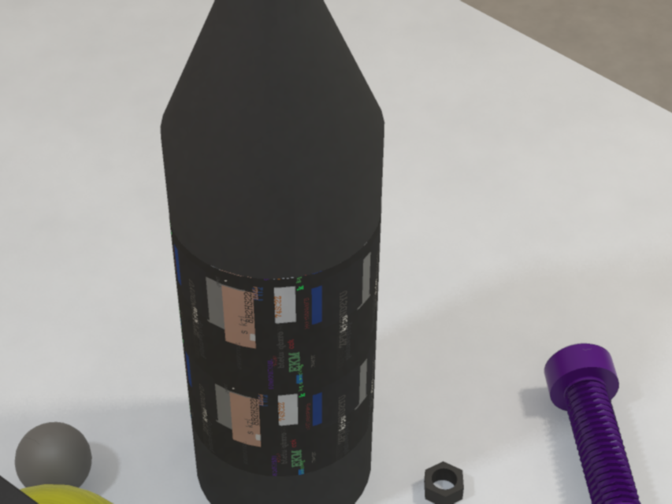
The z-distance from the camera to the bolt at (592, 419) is 57 centimeters.
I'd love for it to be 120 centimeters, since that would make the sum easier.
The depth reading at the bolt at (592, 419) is 57 centimeters.
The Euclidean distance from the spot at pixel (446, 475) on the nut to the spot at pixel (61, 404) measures 18 centimeters.
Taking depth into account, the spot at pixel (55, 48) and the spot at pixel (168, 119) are 38 centimeters apart.
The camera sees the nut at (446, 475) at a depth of 58 centimeters.
